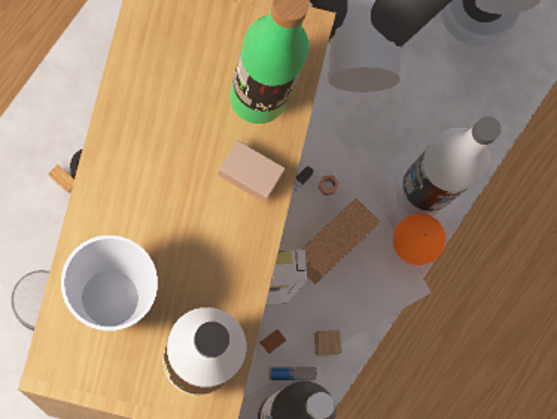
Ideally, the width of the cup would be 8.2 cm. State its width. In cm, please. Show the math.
Distance: about 106.3 cm
Edges: (61, 283), (157, 283)
Size in the image = 157 - 61 = 96 px
Focal length: about 1140 px
Physical size = distance * size in the image / focal length = 106.3 * 96 / 1140 = 9.0 cm
